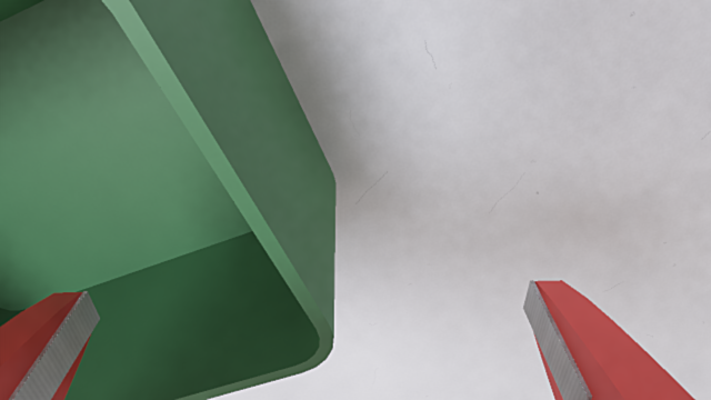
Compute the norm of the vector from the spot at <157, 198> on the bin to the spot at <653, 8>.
It's about 5.8 inches.
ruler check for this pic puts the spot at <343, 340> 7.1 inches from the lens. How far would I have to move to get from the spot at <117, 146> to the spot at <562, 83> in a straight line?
5 inches
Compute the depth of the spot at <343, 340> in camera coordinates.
It's 7.1 inches away.
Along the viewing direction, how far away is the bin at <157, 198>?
That's 5.4 inches.
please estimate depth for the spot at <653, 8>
The camera is 4.5 inches from the spot at <653, 8>.
